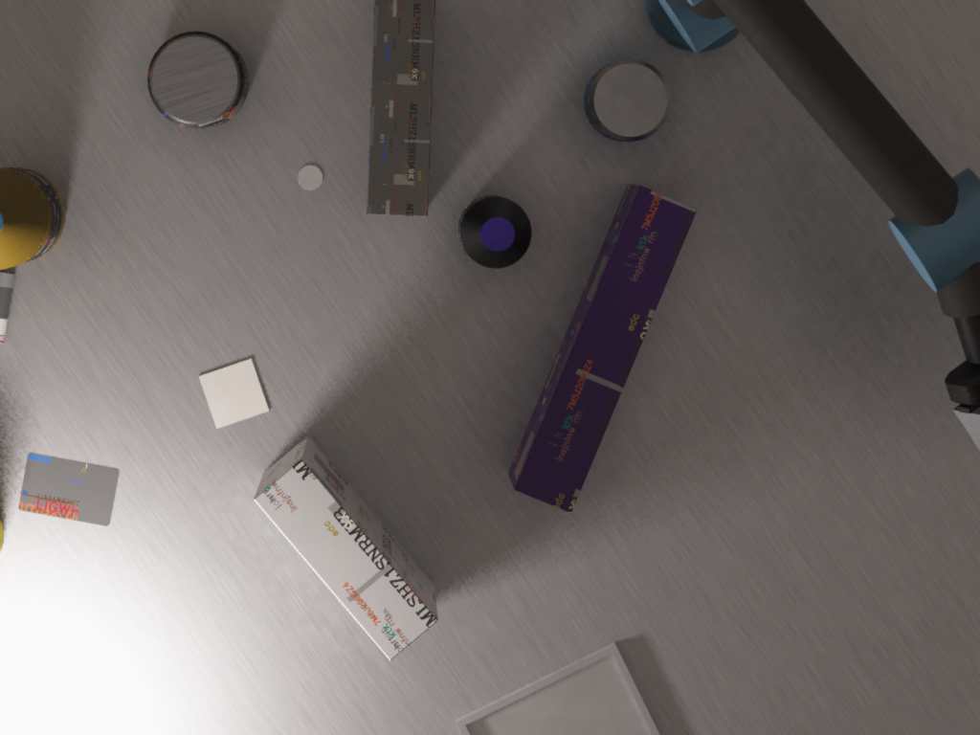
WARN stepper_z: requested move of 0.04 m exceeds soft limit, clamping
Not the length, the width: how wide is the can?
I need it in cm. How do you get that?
Distance from the camera ≈ 365.8 cm
Endpoints: (584, 100), (670, 100)
Span in pixels = 670 - 584 = 86 px
Focal length ≈ 4070 px
True span = distance from the camera * span in pixels / focal length = 365.8 * 86 / 4070 = 7.7 cm
